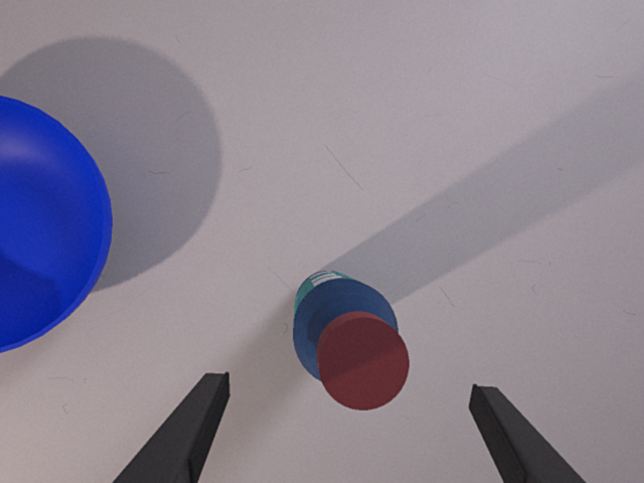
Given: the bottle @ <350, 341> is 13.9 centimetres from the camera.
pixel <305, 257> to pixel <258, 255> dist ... 3.9 centimetres
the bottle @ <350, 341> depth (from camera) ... 13.9 centimetres
